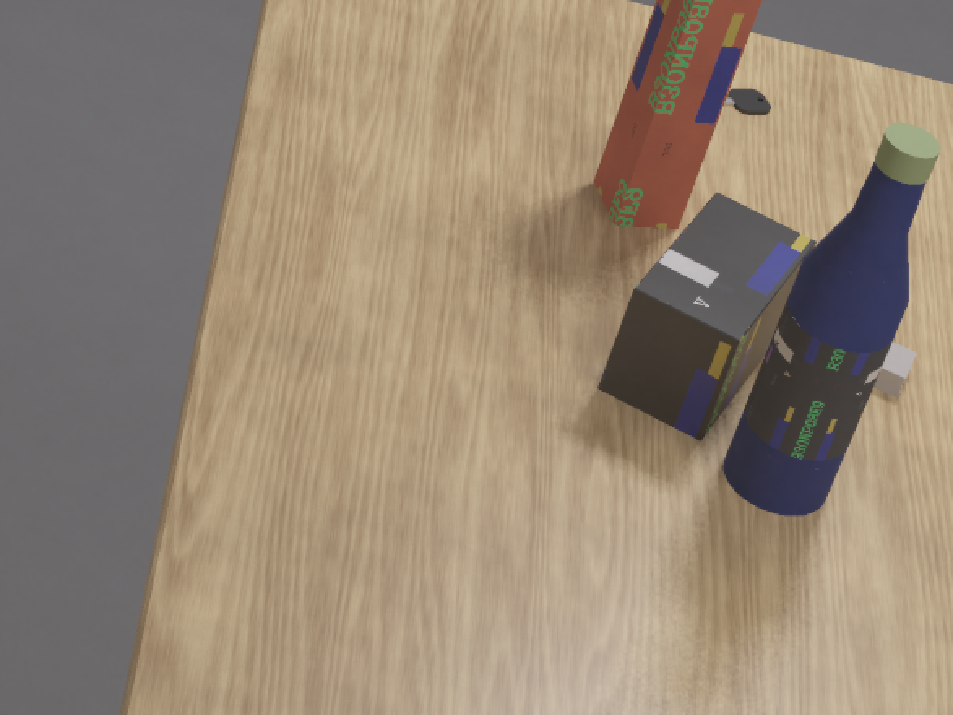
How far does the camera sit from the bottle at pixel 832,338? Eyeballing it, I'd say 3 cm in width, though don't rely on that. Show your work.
Physical size ≈ 5.9 cm
Edges: (788, 297), (893, 339)
Size in pixels = √((893 - 788)² + (339 - 297)²) = 113 px
Focal length ≈ 3290 px
Depth = focal length · physical size / size in pixels = 3290 · 5.9 / 113 = 171.8 cm
